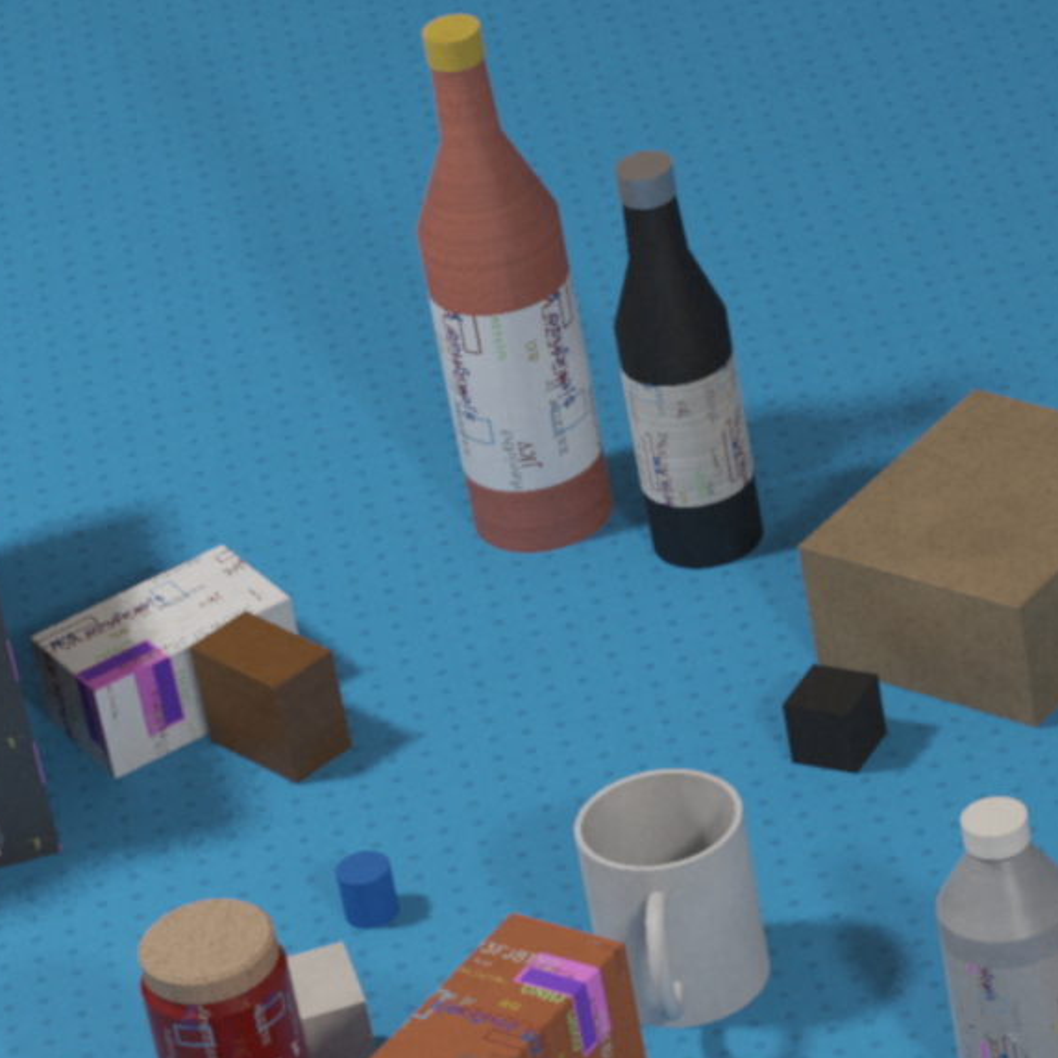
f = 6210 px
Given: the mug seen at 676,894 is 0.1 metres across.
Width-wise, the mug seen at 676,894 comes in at 0.1 metres.
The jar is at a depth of 3.59 metres.
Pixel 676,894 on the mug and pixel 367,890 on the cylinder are 0.26 metres apart.
